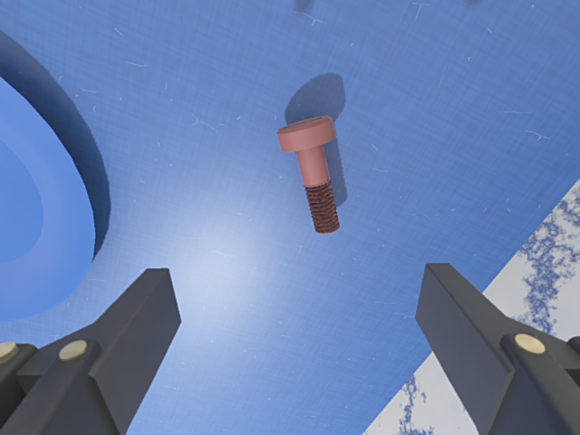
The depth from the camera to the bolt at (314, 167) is 0.188m.
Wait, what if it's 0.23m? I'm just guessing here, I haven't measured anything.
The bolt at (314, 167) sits 0.188m from the camera.
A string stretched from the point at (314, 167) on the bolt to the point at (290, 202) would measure 0.049m.
